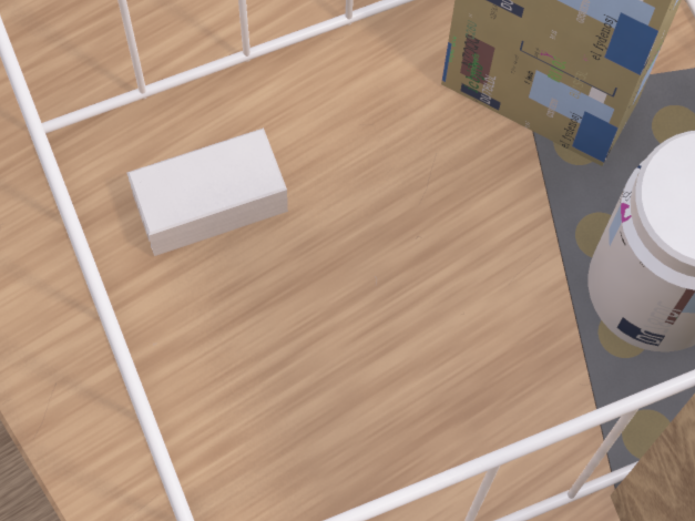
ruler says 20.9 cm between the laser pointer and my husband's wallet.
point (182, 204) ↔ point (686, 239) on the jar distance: 22.2 cm
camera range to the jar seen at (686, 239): 62.7 cm
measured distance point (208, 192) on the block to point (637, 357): 20.4 cm
